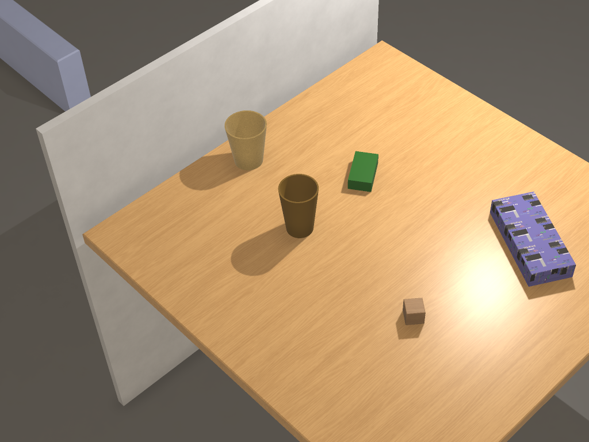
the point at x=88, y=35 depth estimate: 3.39 m.
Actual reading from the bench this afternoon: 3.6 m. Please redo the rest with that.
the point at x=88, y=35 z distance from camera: 3.6 m.
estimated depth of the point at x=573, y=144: 3.14 m.
